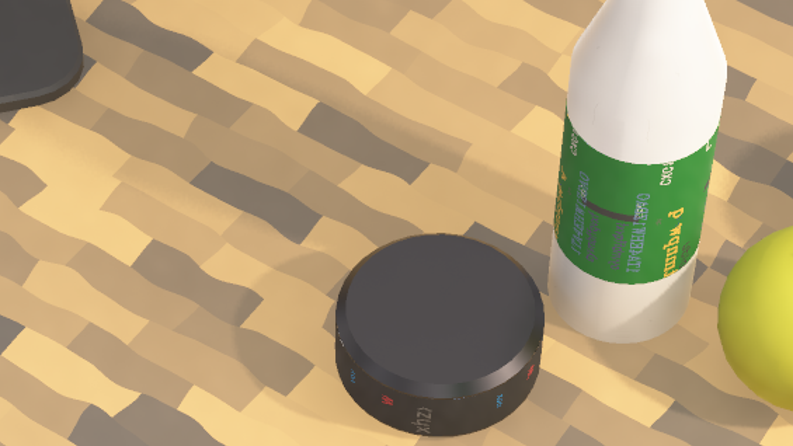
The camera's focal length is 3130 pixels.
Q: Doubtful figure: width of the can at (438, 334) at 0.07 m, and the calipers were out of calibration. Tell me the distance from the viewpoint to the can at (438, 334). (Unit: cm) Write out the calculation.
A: Physical size ≈ 8.3 cm
Edges: (336, 335), (542, 335)
Apparent size = 542 - 336 = 206 px
Depth = focal length × physical size / apparent size = 3130 × 8.3 / 206 = 126.1 cm
